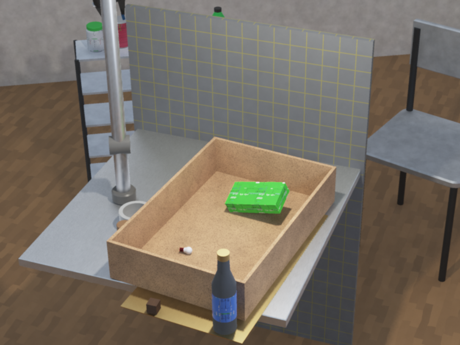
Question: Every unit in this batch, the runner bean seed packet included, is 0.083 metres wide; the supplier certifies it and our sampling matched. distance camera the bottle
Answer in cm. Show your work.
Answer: Real size ~ 5.8 cm
Endpoints: (212, 292), (236, 291)
Size in the image = sqrt((236 - 212)**2 + (292 - 291)**2) = 24 px
Focal length ~ 980 px
Depth = focal length * real size / size in the image = 980 * 5.8 / 24 = 236.8 cm
